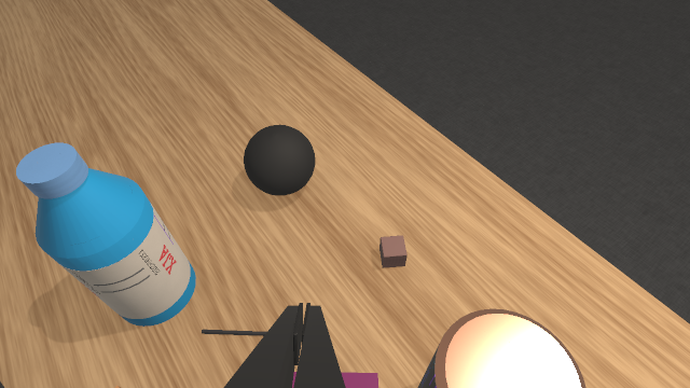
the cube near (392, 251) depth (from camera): 336 mm
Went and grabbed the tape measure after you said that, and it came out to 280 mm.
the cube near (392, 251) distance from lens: 280 mm
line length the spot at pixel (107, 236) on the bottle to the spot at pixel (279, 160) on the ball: 125 mm
